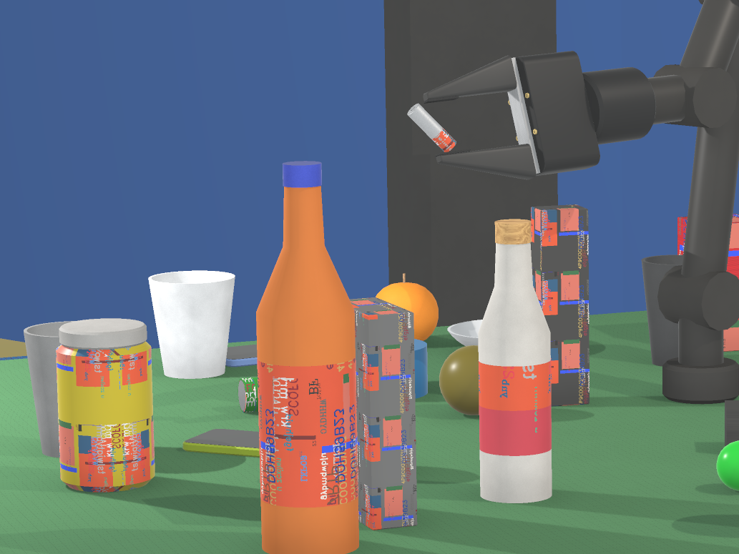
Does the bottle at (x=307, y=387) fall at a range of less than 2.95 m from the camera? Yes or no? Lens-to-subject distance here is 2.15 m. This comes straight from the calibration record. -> yes
